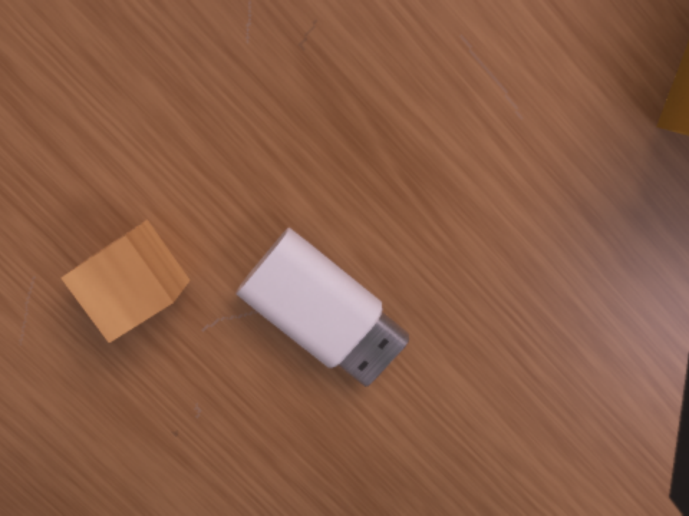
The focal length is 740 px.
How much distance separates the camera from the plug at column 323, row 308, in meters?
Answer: 0.158
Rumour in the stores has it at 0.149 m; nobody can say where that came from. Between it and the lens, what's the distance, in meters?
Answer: 0.158
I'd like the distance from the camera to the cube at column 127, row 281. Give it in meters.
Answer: 0.151
